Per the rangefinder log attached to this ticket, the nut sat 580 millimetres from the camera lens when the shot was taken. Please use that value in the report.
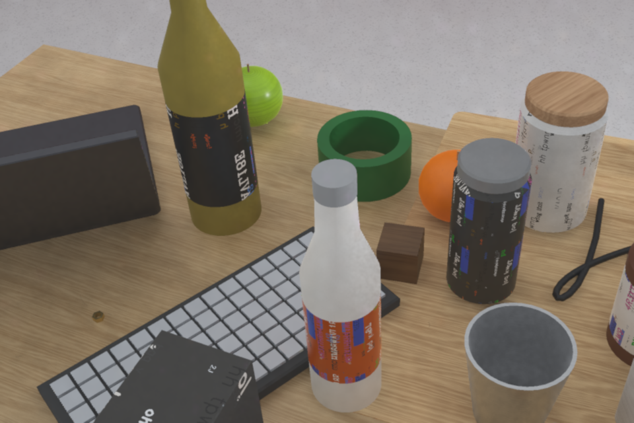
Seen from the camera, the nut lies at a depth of 580 millimetres.
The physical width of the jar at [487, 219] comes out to 48 millimetres.
